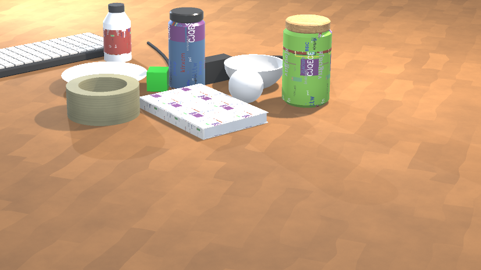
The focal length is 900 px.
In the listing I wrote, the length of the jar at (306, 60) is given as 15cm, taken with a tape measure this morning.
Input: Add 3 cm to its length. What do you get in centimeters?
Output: 18 cm
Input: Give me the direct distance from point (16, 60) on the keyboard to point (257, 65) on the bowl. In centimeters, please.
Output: 45 cm
